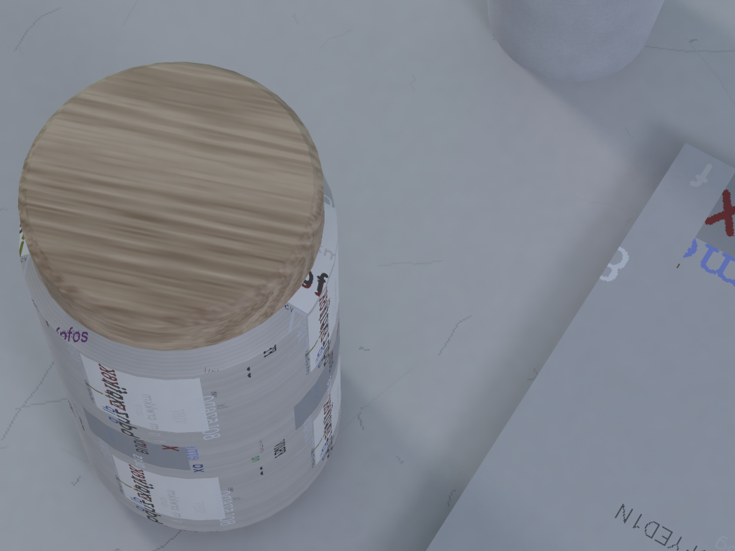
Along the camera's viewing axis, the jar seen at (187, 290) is 0.365 metres out.
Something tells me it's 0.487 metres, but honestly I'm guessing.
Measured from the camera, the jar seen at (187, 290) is 0.365 metres away.
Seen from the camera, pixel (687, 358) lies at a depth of 0.482 metres.
